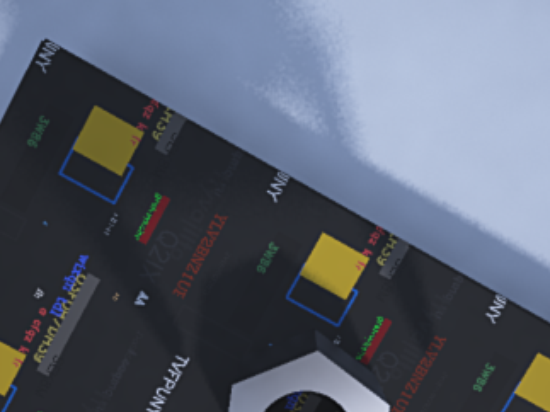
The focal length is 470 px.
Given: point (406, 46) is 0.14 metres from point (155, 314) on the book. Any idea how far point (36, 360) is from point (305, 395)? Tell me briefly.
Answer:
Straight line: 0.09 metres.
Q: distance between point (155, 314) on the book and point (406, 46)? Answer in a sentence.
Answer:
I'll go with the given 0.14 metres.
